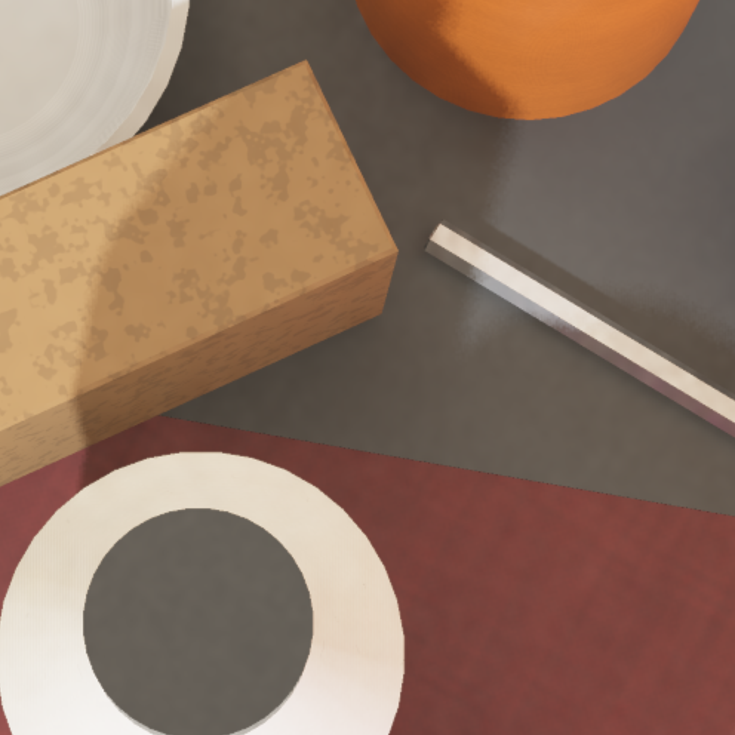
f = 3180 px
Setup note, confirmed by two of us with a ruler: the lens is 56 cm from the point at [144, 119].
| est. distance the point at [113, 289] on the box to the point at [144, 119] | 4.7 cm |
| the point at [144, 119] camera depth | 56 cm |
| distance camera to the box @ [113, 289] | 52.5 cm |
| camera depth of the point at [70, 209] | 52.7 cm |
